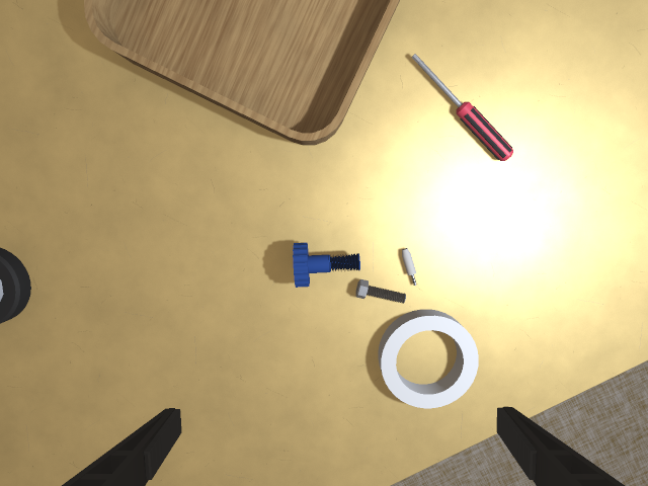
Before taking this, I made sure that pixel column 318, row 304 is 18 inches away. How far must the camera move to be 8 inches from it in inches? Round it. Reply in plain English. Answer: Going by the figure you gave, it's 10 inches.
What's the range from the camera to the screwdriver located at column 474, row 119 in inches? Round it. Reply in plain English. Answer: Seen from the camera, the screwdriver located at column 474, row 119 lies at a depth of 16 inches.
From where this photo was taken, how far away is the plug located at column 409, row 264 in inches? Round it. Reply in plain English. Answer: The distance from the camera to the plug located at column 409, row 264 is 17 inches.
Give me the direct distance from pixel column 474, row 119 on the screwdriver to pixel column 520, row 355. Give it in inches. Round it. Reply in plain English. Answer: Measured in 3D, the distance from pixel column 474, row 119 on the screwdriver to pixel column 520, row 355 is 11 inches.
